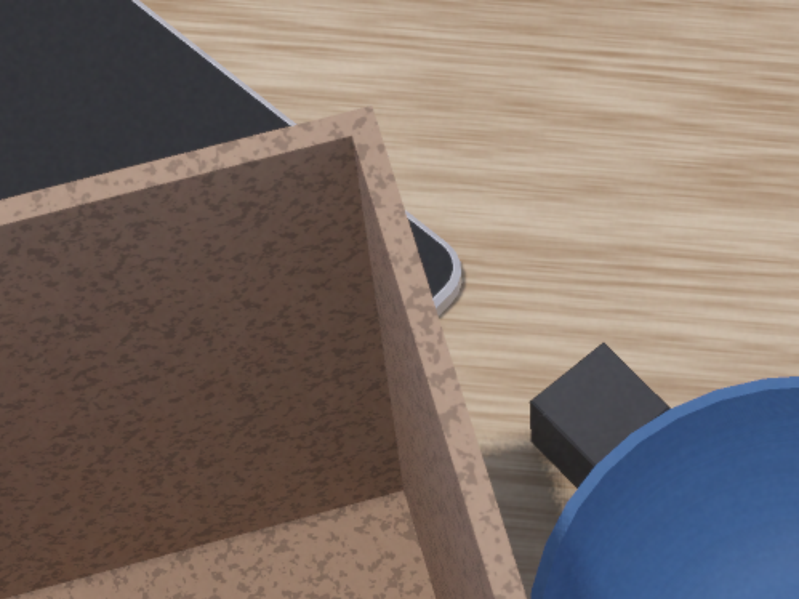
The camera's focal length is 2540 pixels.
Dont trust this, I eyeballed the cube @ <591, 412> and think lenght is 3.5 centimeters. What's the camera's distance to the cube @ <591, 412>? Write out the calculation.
Actual span ≈ 3.1 cm
Edges: (543, 453), (634, 375)
Span in pixels = √((634 - 543)² + (453 - 375)²) = 120 px
Distance = focal length · actual span / span in pixels = 2540 · 3.1 / 120 = 65.6 cm
